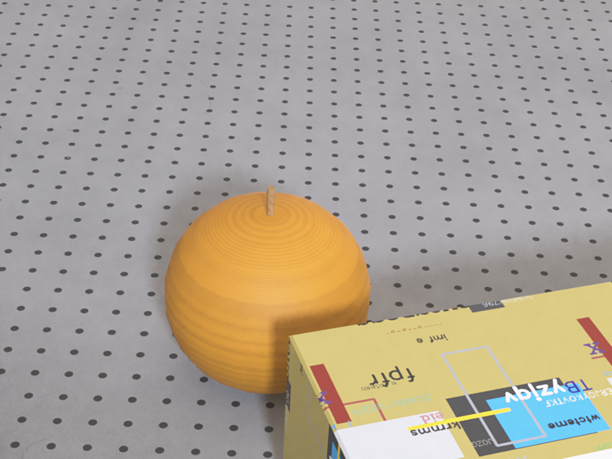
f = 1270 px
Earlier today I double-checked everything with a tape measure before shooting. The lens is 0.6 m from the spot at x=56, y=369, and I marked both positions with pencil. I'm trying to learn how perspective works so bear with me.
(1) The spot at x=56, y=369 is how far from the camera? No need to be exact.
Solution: 0.6 m
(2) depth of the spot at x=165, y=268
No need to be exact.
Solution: 0.67 m
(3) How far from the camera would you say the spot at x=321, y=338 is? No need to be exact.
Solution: 0.49 m
